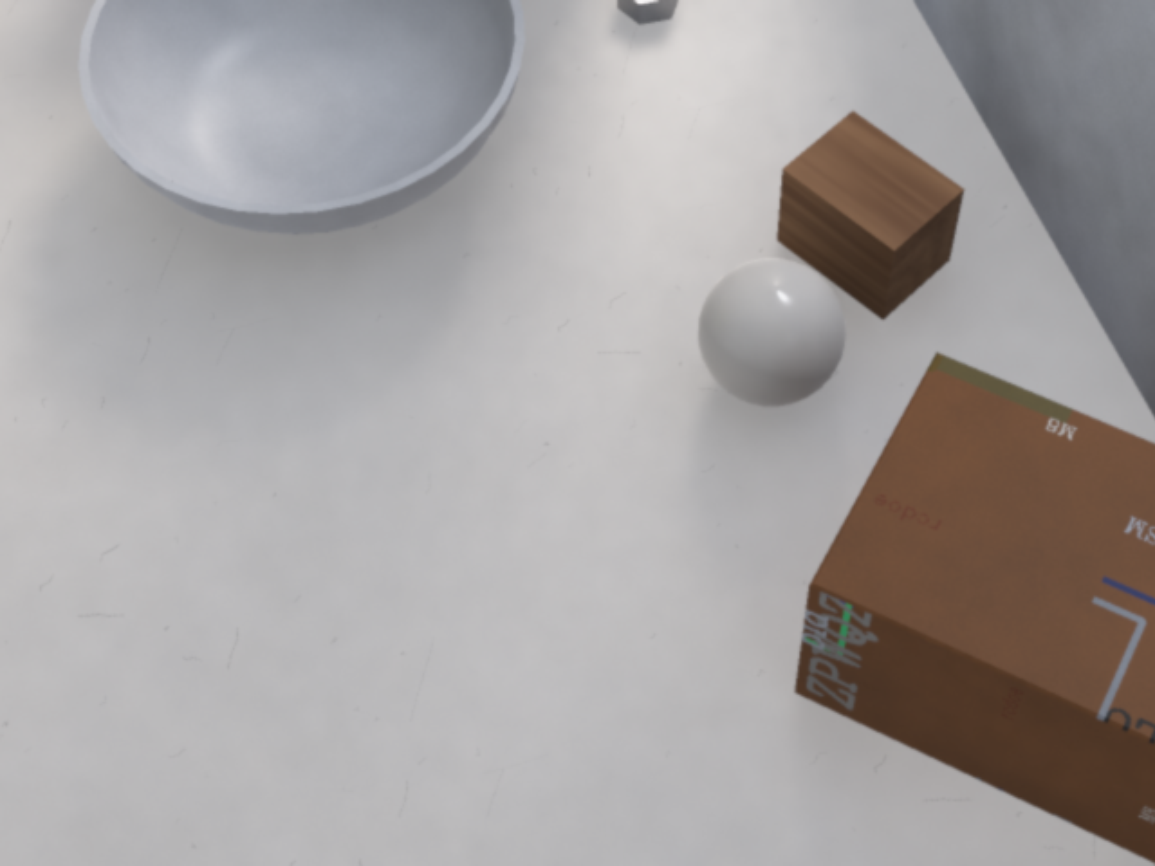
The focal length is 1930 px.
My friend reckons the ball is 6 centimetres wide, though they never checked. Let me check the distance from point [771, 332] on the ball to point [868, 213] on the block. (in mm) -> 54 millimetres.
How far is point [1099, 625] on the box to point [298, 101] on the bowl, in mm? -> 317 millimetres.
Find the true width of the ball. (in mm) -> 41 millimetres.
